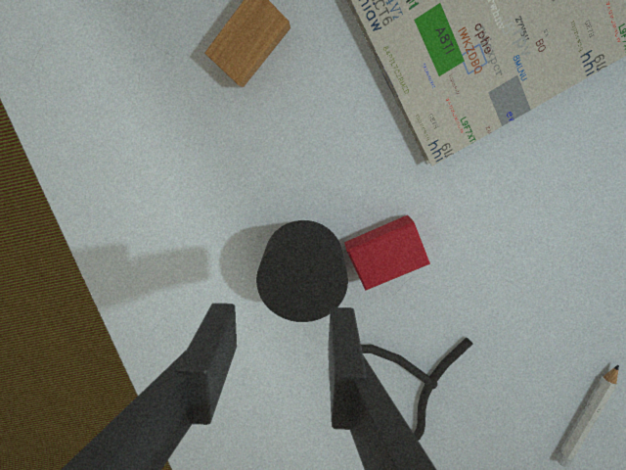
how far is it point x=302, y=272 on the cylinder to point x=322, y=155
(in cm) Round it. 7 cm.
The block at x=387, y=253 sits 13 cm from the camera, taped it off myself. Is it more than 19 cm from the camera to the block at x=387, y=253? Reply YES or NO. NO.
